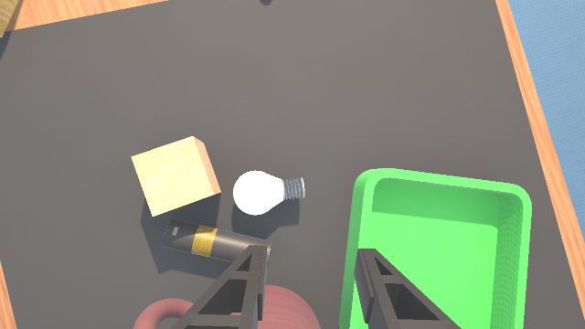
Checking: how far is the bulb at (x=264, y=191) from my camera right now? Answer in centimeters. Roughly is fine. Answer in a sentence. The camera is 19 cm from the bulb at (x=264, y=191).
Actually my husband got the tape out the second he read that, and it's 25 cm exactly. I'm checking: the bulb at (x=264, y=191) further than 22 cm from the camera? yes
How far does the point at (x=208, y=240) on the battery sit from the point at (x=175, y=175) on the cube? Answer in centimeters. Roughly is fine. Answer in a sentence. I get 6 cm.
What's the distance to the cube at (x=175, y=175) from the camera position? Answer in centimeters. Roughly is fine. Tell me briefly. Depth: 23 cm.
